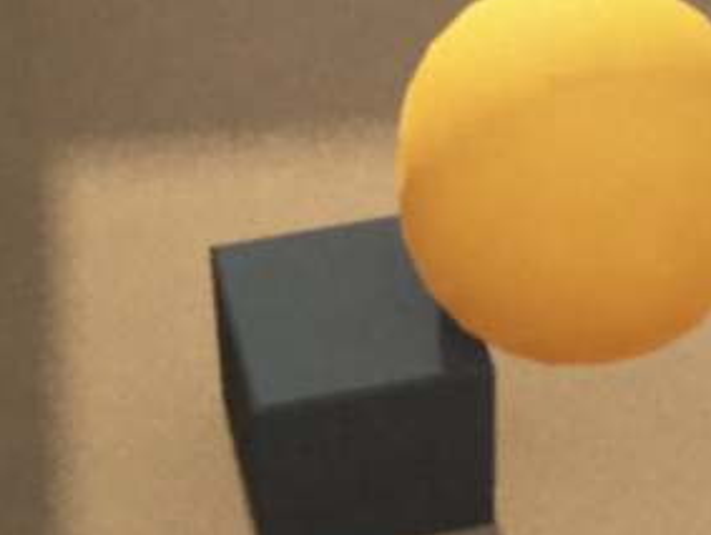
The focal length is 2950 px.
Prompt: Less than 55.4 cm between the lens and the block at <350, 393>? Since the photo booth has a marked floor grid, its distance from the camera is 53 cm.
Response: yes

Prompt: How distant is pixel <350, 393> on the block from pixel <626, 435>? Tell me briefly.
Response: Straight line: 7.5 cm.

